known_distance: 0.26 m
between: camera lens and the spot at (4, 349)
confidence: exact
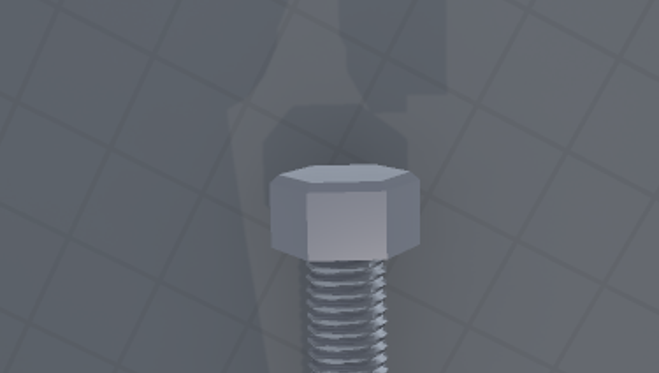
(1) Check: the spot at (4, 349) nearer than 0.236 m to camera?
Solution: nope
